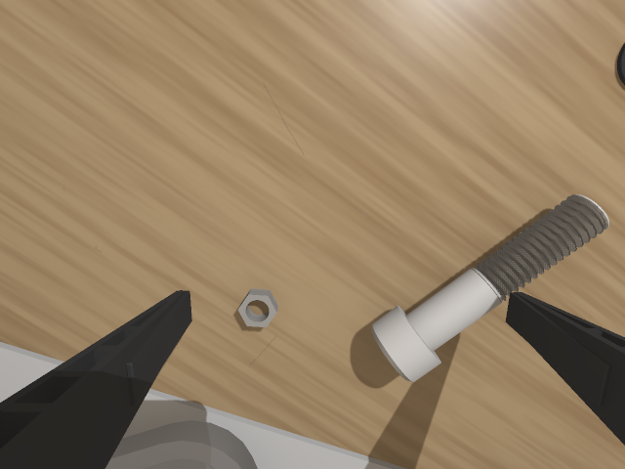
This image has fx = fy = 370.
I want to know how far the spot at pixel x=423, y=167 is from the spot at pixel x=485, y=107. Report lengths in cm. roughly 3 cm
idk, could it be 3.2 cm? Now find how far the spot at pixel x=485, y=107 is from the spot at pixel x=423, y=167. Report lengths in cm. roughly 3 cm
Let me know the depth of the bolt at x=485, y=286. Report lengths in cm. roughly 12.4 cm
